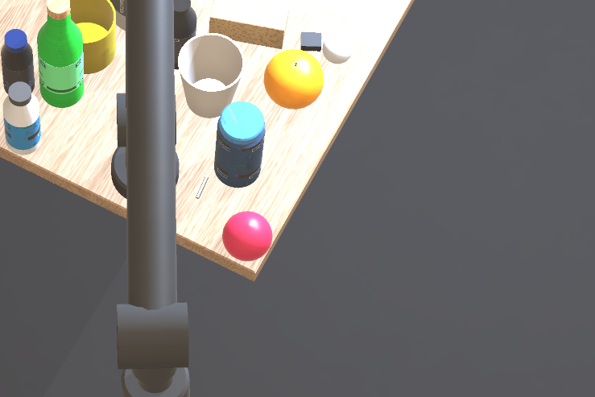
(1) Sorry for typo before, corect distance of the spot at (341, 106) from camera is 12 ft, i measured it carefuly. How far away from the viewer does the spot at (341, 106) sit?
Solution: Depth: 12 ft.
